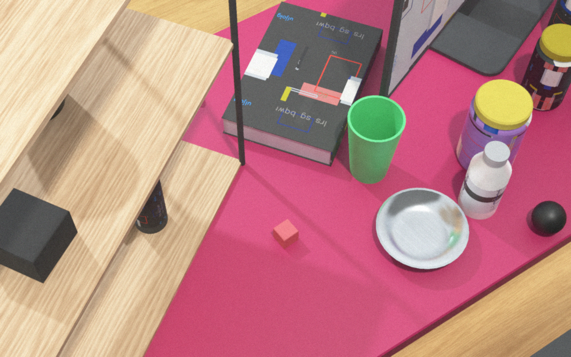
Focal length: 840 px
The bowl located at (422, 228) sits 1075 mm from the camera.
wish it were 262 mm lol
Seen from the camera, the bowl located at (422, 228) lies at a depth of 1075 mm.
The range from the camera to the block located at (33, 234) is 749 mm.
